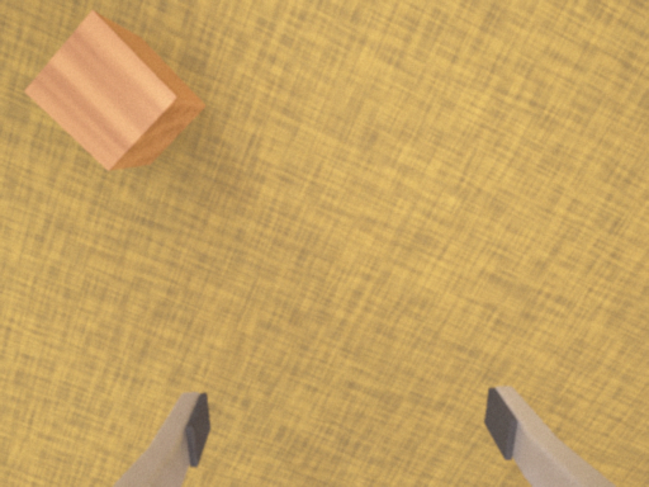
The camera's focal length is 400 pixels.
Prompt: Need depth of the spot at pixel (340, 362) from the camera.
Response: 174 mm

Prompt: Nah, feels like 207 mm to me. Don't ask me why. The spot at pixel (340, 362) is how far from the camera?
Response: 174 mm

